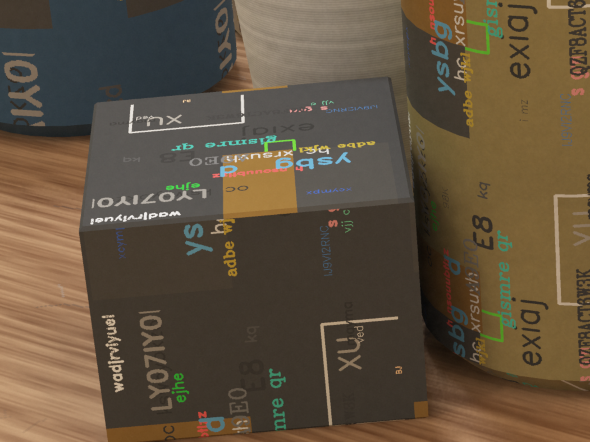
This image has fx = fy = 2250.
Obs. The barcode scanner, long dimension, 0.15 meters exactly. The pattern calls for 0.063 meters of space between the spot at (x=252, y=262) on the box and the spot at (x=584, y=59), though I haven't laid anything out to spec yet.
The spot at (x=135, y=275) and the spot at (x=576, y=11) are 0.104 meters apart.
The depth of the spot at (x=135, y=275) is 0.46 meters.
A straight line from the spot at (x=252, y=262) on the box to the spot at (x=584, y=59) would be 0.079 meters long.
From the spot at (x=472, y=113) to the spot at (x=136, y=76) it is 0.181 meters.
